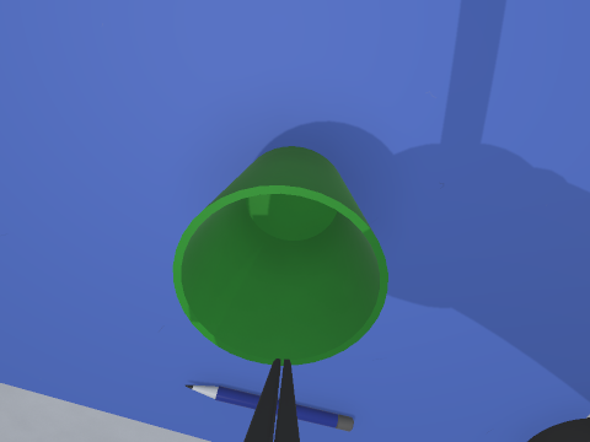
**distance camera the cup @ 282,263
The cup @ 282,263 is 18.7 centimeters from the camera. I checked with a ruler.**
18.7 centimeters

